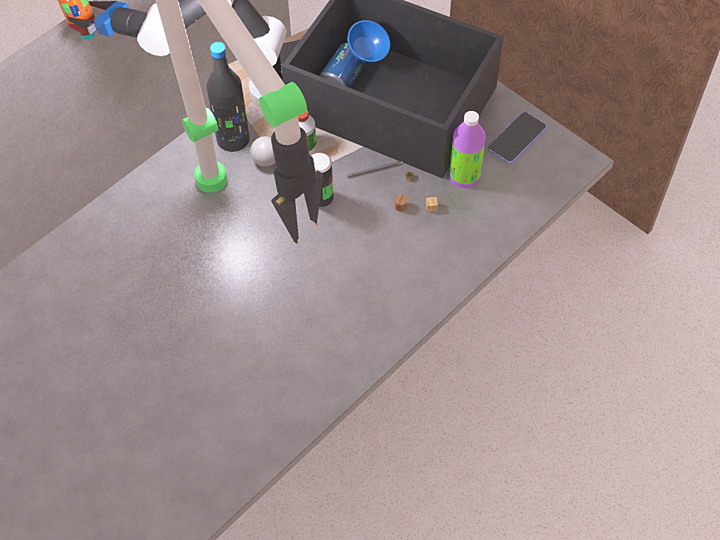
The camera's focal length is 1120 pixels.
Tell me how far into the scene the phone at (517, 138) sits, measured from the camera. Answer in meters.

2.56

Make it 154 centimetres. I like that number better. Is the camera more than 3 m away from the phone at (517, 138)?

No

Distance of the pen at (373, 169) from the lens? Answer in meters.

2.52

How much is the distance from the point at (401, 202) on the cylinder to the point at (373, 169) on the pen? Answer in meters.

0.12

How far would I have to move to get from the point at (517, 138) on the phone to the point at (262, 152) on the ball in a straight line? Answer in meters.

0.58

